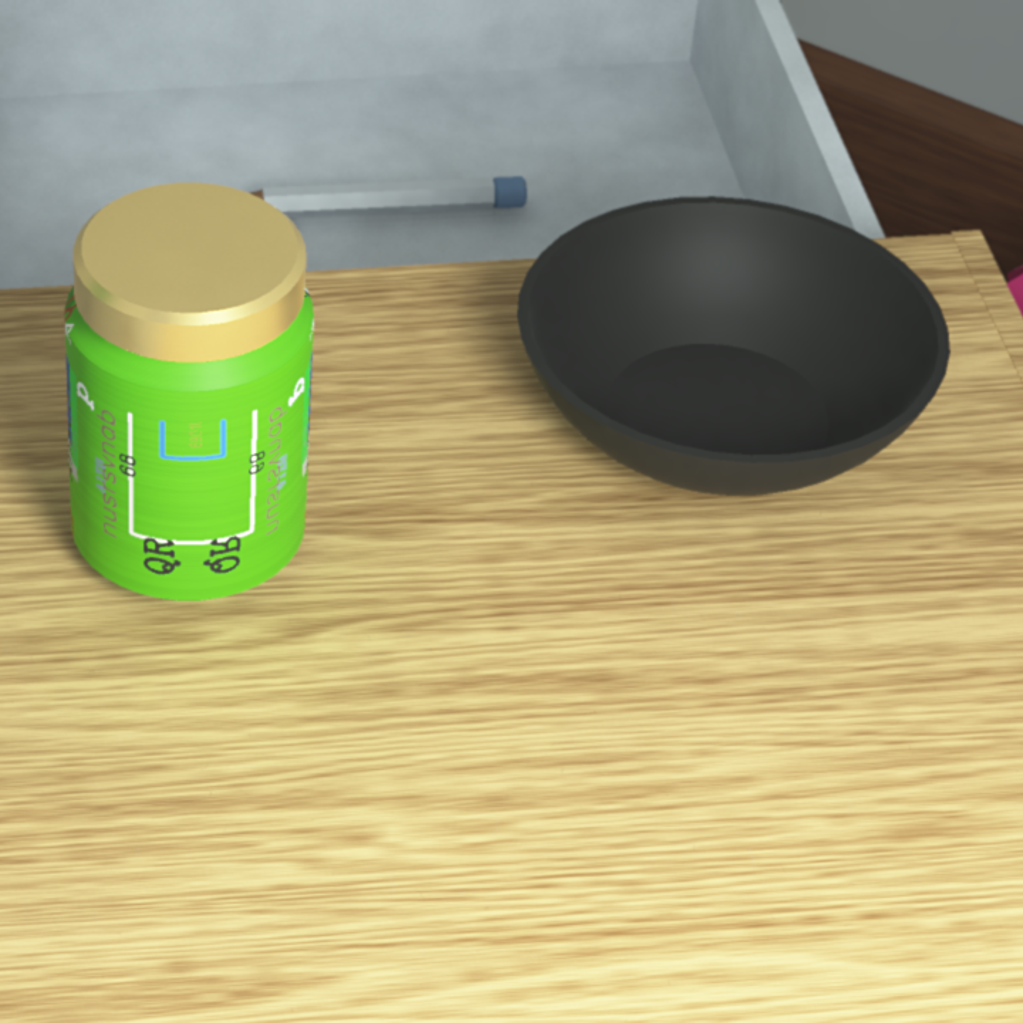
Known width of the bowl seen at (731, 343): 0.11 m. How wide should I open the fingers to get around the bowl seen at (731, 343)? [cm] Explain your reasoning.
True size ≈ 11.0 cm (given)
Answer: 11.0 cm
